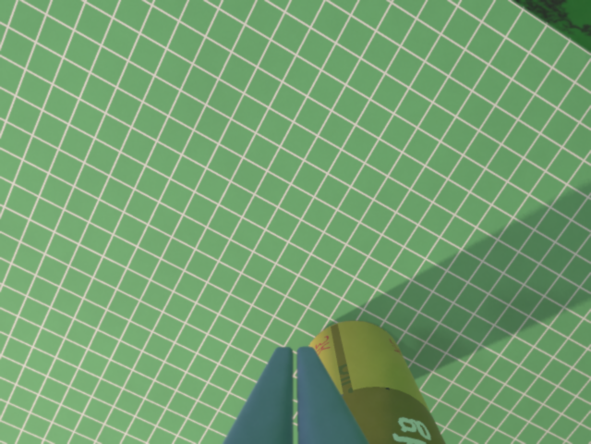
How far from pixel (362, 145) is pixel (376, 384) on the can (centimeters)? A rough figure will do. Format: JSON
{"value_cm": 13}
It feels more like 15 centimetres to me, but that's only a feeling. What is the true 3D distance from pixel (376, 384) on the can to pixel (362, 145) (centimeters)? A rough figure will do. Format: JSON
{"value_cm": 13}
